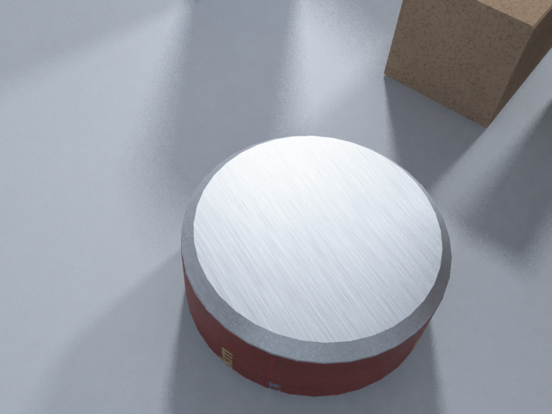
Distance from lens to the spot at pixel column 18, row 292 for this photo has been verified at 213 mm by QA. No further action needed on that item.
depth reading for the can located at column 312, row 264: 186 mm
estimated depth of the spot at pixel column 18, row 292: 213 mm
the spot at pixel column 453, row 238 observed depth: 238 mm
